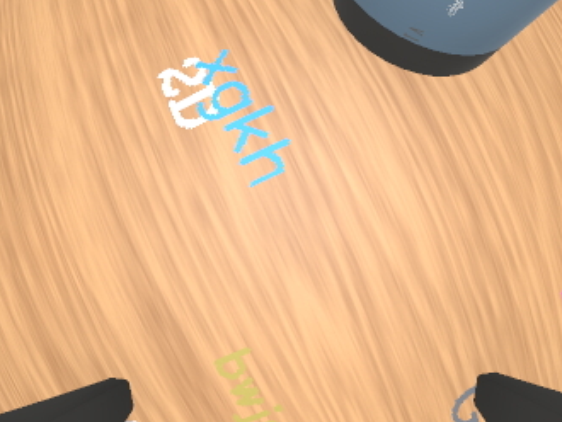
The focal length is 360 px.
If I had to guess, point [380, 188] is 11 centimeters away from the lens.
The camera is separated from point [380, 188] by 9.2 centimeters.
